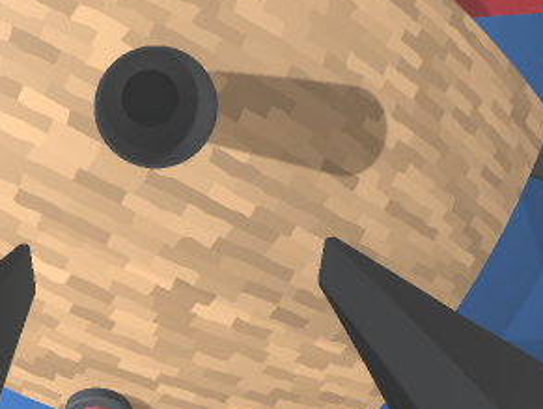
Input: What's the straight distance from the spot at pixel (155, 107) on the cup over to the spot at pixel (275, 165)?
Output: 13.7 cm
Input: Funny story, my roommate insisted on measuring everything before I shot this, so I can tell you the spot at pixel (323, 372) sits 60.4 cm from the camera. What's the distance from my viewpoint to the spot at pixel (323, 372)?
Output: Depth: 60.4 cm.
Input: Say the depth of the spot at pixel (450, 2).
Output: It's 48.6 cm away.
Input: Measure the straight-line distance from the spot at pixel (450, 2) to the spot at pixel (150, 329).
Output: Straight line: 58.1 cm.
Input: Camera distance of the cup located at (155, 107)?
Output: It's 40.3 cm away.
